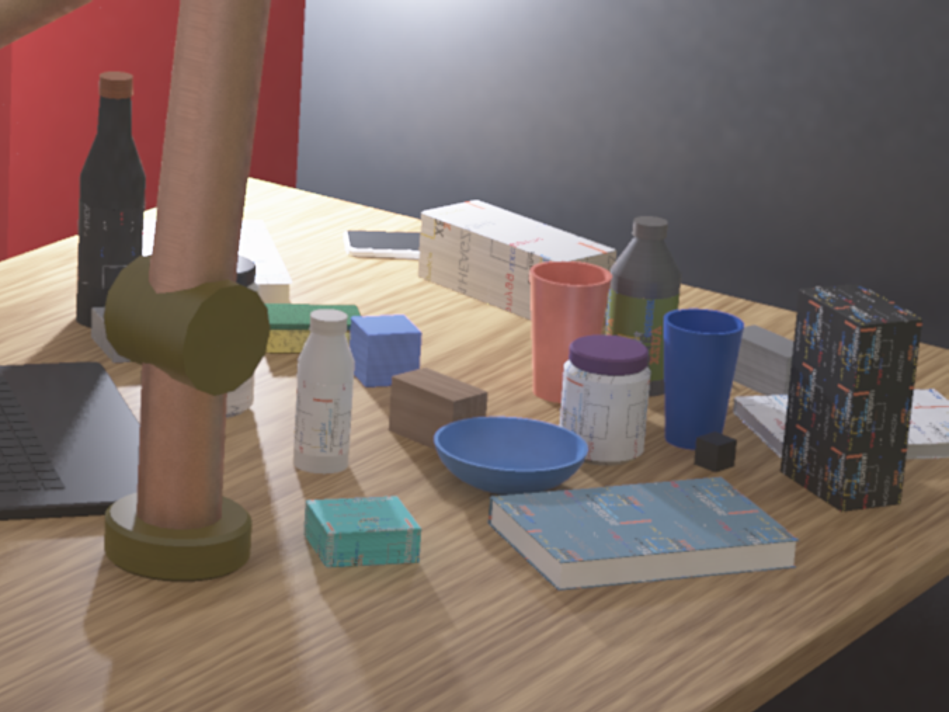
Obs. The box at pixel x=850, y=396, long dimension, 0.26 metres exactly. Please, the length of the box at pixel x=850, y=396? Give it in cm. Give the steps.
Physical span ≈ 26.0 cm (given)
No estimate is needed, so the answer is 26.0 cm.
